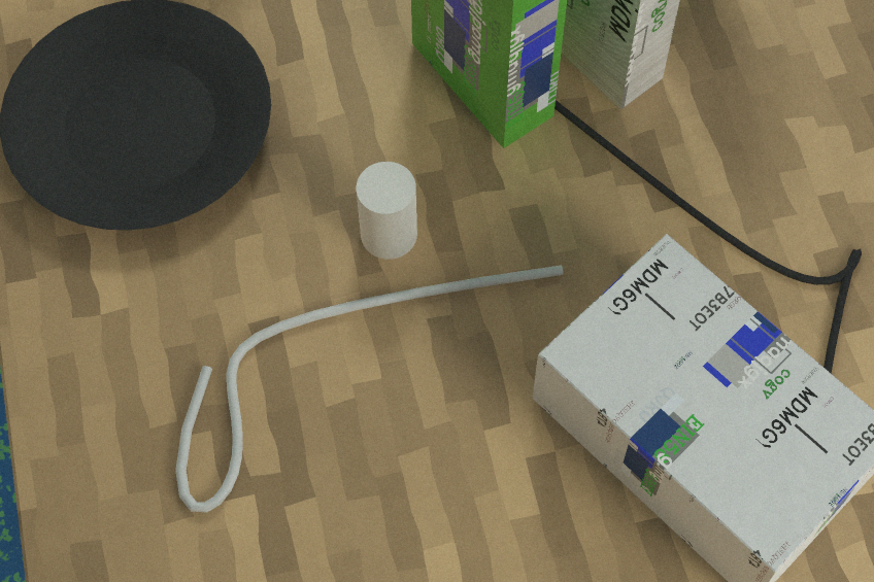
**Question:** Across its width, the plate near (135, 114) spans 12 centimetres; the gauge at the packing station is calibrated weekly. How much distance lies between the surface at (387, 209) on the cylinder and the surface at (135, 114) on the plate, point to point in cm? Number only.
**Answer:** 14

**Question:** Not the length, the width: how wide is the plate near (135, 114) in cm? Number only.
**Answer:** 12

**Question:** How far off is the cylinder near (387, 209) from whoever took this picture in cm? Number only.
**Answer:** 67

